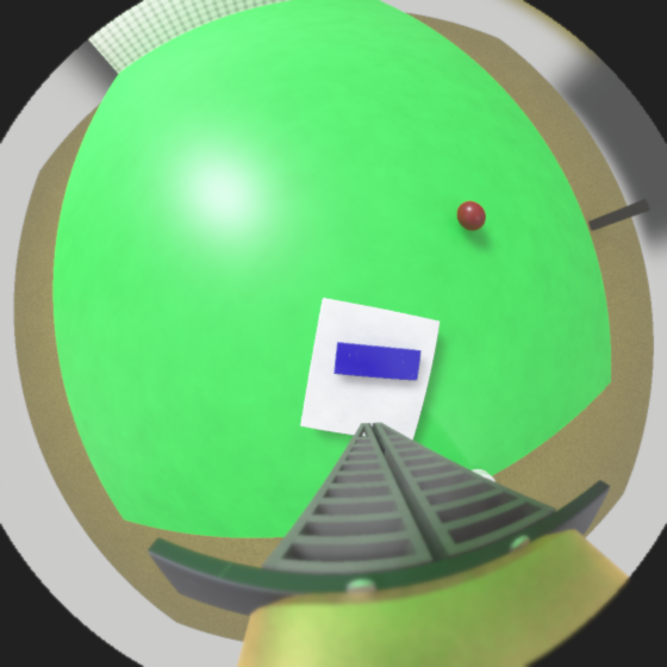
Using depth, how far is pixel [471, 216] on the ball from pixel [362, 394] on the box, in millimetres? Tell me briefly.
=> I'd say 244 mm.
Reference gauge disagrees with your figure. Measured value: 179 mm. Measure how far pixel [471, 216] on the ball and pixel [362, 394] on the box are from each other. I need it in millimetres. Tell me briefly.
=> Straight line: 179 mm.
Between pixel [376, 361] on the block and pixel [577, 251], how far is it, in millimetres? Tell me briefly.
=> 337 mm
